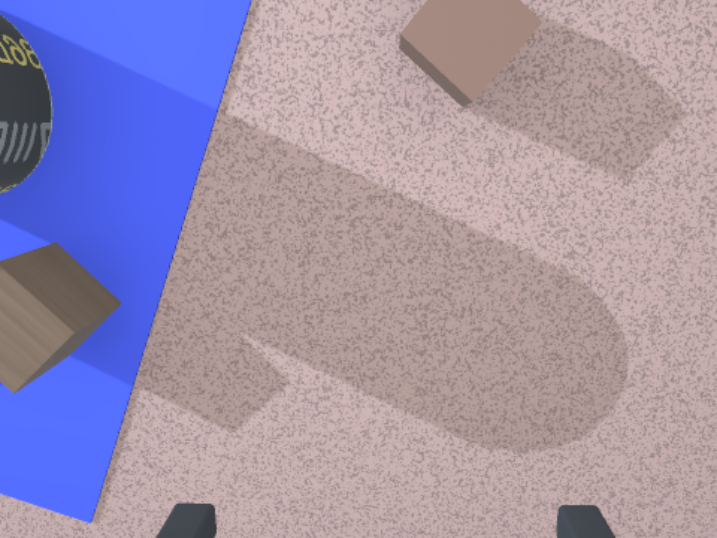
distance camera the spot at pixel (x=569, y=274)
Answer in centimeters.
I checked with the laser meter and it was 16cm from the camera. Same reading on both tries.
16
